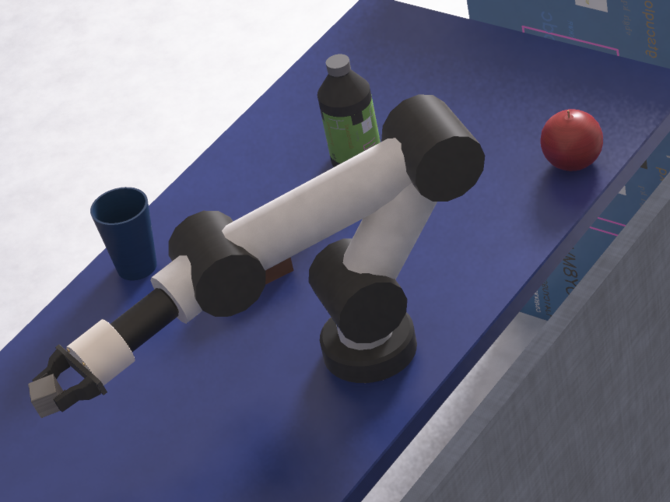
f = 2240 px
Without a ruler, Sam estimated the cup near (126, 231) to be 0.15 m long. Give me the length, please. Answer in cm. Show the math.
Distance from the camera ≈ 279.7 cm
Endpoints: (116, 188), (129, 279)
Size in the image = √((129 − 116)² + (279 − 188)²) = 92 px
True size = distance from the camera × size in the image ÷ focal length = 279.7 × 92 ÷ 2240 = 11.5 cm
